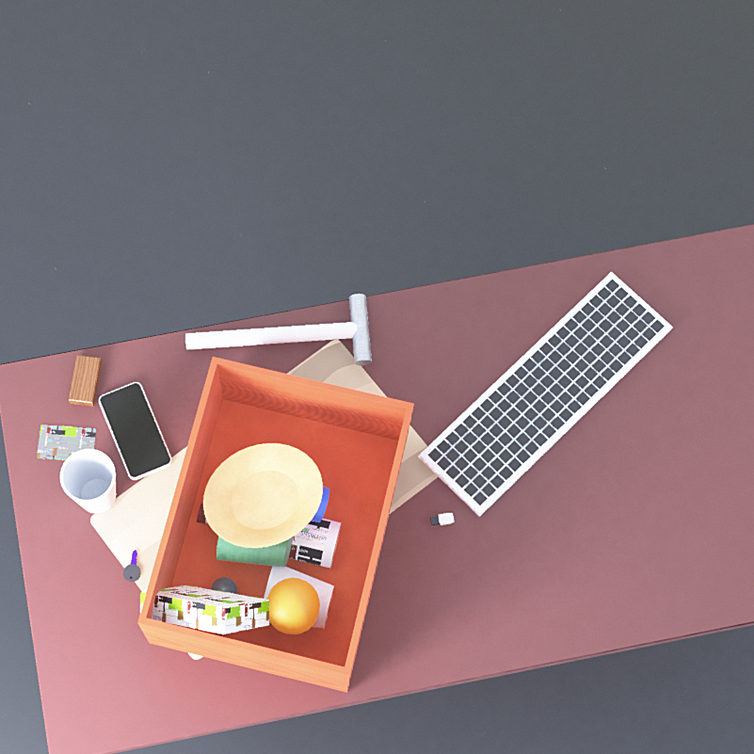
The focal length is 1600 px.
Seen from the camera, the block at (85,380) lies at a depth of 8.1ft.
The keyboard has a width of 0.4ft.
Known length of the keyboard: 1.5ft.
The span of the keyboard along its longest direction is 1.5ft.
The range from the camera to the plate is 8ft.
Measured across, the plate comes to 0.6ft.
